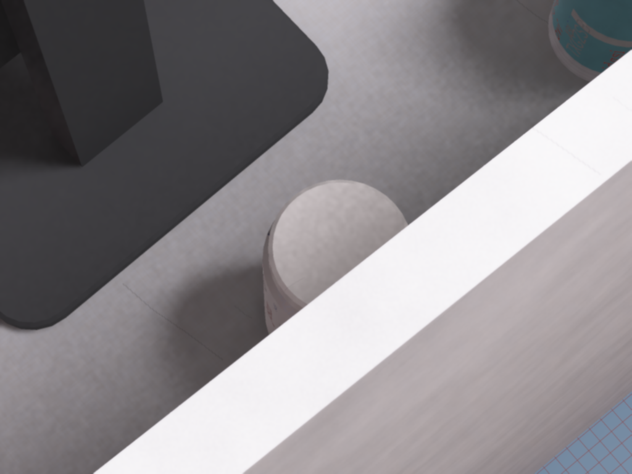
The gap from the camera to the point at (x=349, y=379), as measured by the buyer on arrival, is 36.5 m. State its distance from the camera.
That 36.5 m doesn't fit this picture. I'd estimate 36.5 cm.
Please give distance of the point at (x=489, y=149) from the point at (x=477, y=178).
About 51.2 cm
